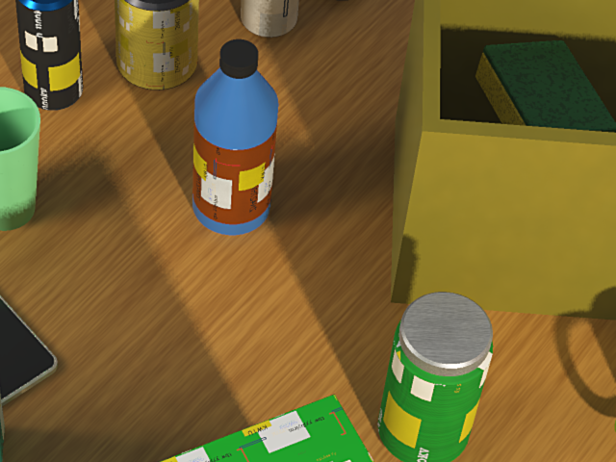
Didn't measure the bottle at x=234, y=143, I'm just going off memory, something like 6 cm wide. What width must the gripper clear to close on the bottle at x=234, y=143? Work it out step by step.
Depth ≈ 143.7 cm
Endpoints: (193, 136), (275, 138)
Size in pixels = √((275 − 193)² + (138 − 136)²) = 82 px
Focal length ≈ 1780 px
True size = depth × size in pixels ÷ focal length = 143.7 × 82 ÷ 1780 = 6.6 cm
